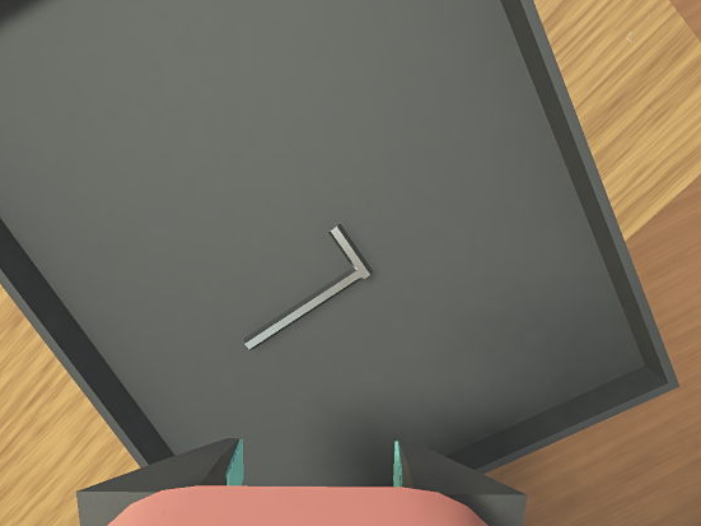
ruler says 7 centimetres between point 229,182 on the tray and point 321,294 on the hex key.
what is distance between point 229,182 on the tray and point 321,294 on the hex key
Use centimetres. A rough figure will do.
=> 7 centimetres
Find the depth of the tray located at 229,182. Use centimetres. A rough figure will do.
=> 23 centimetres
